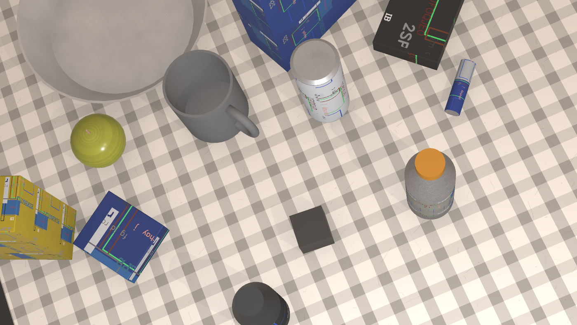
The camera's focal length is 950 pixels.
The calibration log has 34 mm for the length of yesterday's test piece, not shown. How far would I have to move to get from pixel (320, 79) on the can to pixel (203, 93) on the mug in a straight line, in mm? 207 mm.
